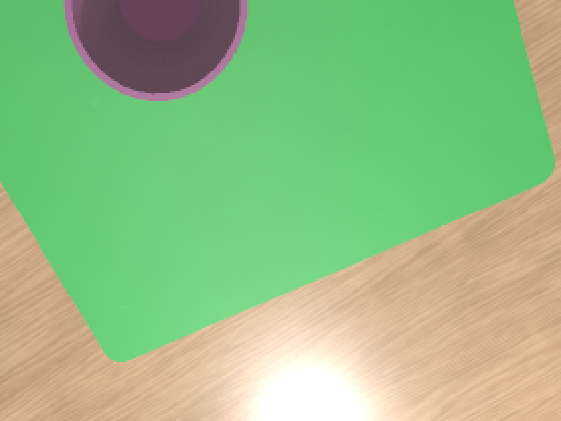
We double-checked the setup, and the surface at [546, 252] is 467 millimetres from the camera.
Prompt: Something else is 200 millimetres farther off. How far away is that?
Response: 667 millimetres.

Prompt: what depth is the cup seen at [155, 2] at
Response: Approx. 378 millimetres.

